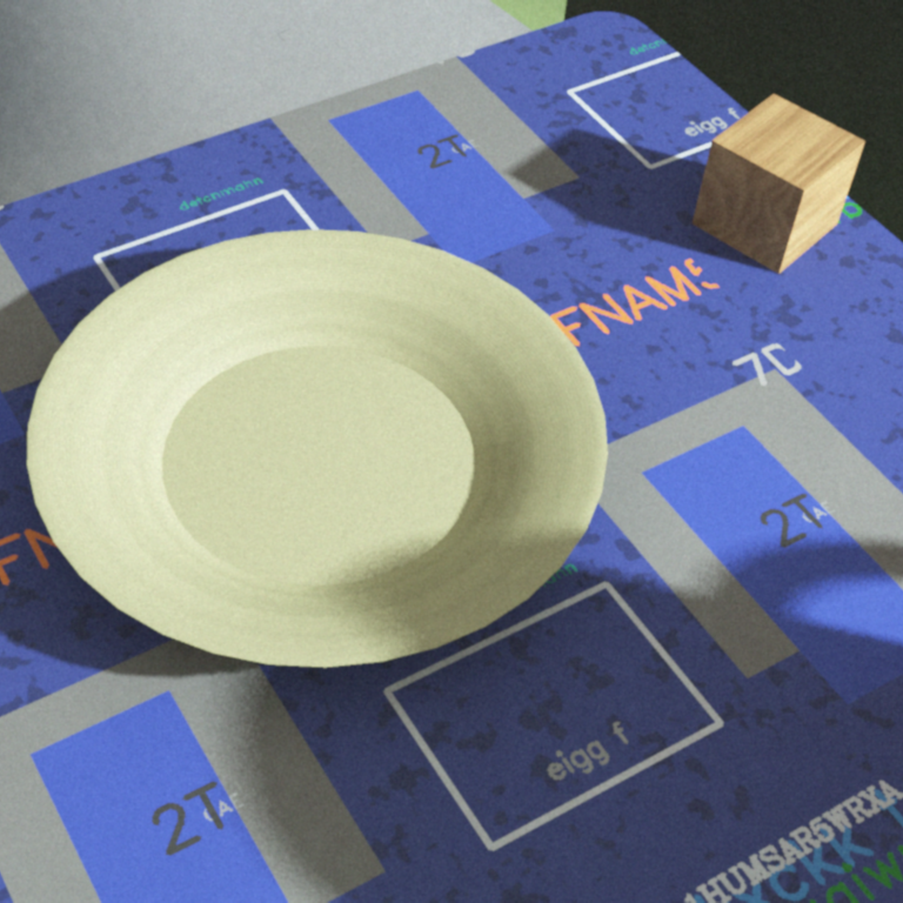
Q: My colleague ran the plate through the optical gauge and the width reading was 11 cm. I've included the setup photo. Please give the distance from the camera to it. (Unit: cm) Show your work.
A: Real size = 11.0 cm (given)
Edges: (29, 435), (606, 461)
Apparent size = √((606 - 29)² + (461 - 435)²) = 578 px
Focal length ≈ 1510 px
Distance from the camera = focal length · real size / apparent size = 1510 · 11.0 / 578 = 28.7 cm
